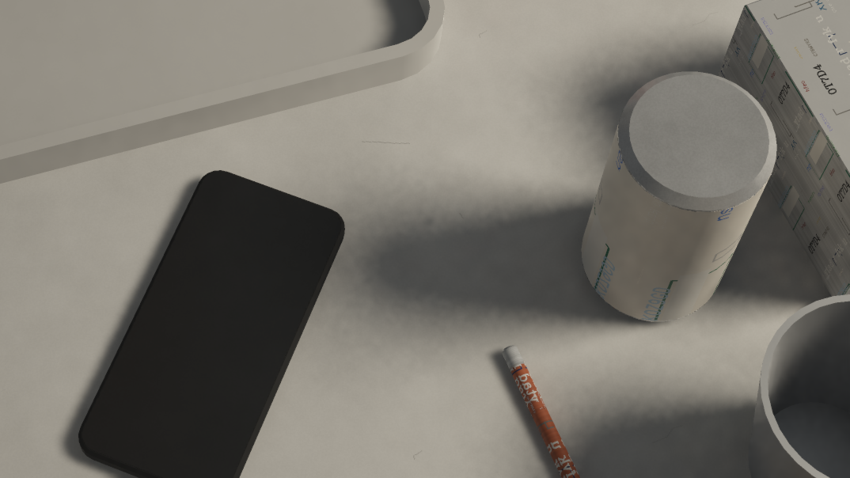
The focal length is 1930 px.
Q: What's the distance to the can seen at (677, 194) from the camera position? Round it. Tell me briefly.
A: About 0.78 metres from the camera.
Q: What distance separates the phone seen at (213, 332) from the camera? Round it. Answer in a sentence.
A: I'd say 0.87 metres.
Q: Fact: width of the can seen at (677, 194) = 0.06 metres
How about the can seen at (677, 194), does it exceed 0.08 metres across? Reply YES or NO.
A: NO
